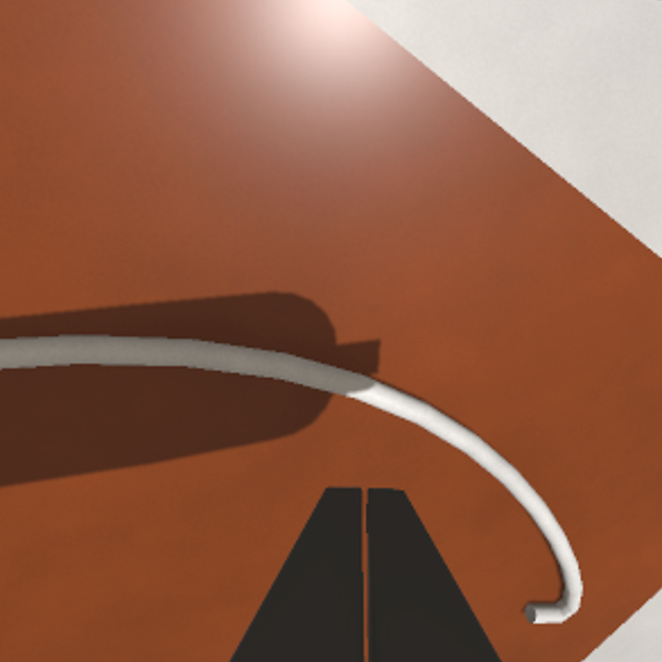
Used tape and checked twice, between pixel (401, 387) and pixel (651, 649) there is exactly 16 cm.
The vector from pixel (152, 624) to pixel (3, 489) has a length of 5 cm.
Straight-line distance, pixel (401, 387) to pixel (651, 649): 16 cm.
